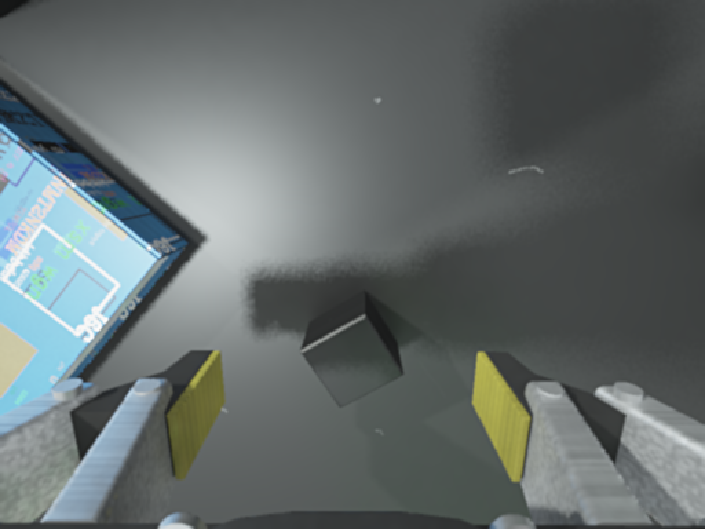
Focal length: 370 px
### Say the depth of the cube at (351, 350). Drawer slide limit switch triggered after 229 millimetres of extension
It's roughly 103 millimetres from the lens.

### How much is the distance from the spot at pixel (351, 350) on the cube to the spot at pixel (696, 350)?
Approximately 117 millimetres.

